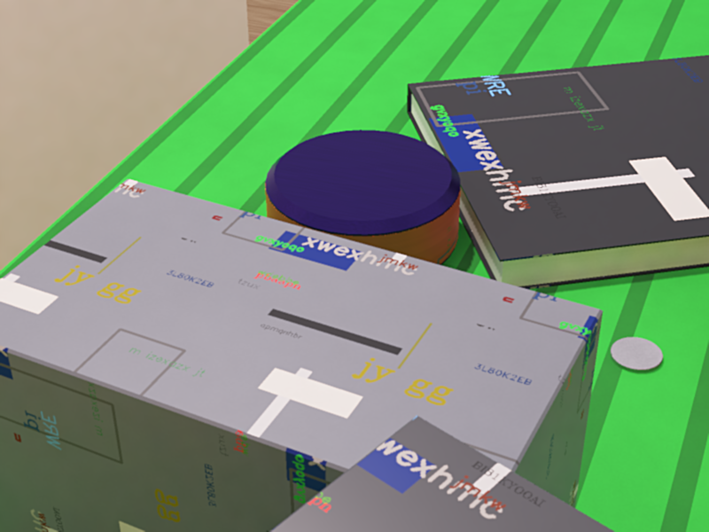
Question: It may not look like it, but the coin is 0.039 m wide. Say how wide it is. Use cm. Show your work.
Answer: True size = 3.9 cm (from the question)
Answer: 3.9 cm
